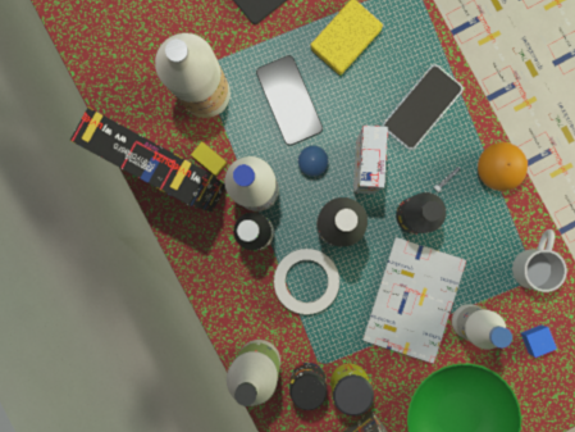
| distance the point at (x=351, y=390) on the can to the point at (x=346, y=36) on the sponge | 0.596 m |
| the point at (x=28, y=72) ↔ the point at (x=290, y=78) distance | 0.621 m |
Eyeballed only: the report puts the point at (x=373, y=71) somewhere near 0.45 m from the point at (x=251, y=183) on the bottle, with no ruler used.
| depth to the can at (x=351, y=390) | 1.248 m |
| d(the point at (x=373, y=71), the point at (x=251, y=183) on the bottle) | 0.412 m |
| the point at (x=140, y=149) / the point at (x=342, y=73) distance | 0.441 m |
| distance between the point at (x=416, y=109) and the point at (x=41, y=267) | 0.68 m |
